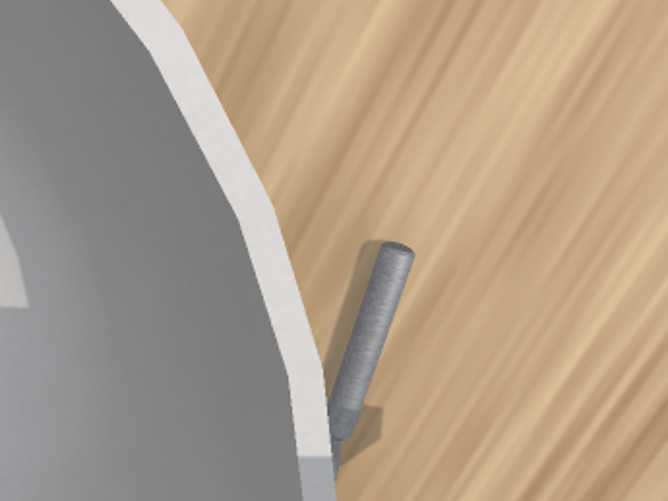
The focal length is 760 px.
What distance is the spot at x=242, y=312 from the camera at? Approx. 75 mm
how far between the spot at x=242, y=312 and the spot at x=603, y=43 Approx. 73 mm
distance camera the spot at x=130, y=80 Approx. 70 mm
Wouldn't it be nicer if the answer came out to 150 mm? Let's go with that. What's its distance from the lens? Approx. 70 mm
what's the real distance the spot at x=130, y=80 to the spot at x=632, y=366 Approx. 98 mm
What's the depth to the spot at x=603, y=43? Approx. 115 mm
